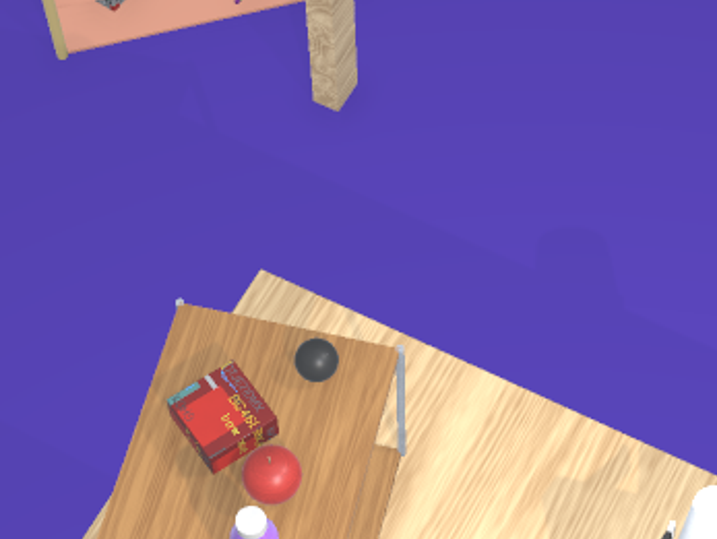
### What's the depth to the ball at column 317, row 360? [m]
1.99 m

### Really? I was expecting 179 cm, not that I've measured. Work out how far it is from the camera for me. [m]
1.99 m

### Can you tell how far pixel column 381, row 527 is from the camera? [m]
2.21 m

